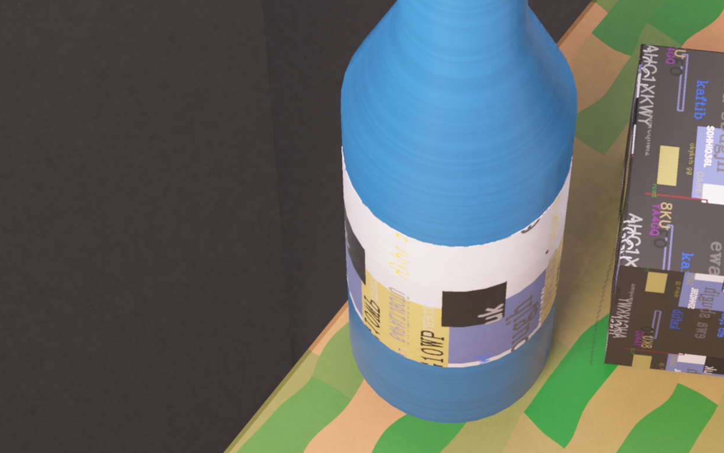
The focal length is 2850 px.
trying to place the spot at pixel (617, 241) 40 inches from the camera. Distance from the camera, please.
33 inches
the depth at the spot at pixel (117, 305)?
55.2 inches
